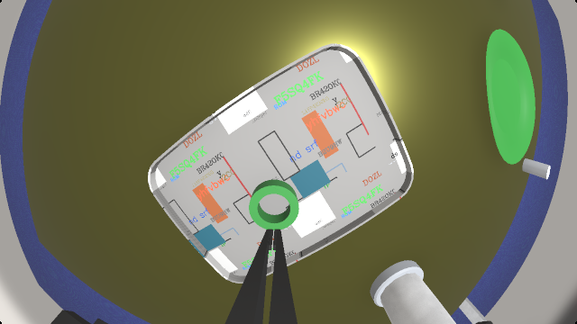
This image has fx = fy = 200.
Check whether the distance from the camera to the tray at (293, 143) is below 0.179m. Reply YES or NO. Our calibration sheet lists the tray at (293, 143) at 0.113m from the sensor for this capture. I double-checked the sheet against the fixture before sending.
YES
